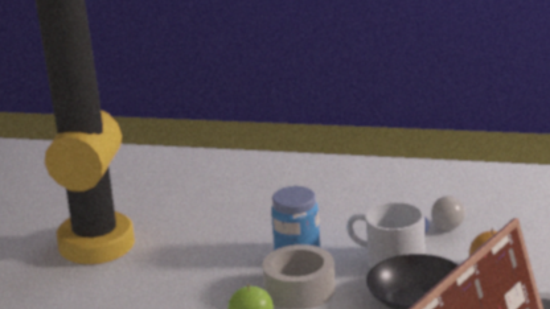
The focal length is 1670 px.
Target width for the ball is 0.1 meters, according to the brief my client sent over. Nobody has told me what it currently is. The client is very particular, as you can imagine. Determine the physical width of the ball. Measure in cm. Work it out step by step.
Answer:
Distance ~ 252.8 cm
Edges: (431, 212), (464, 212)
Apparent span = 464 - 431 = 33 px
Real span = distance * apparent span / focal length = 252.8 * 33 / 1670 = 5.0 cm
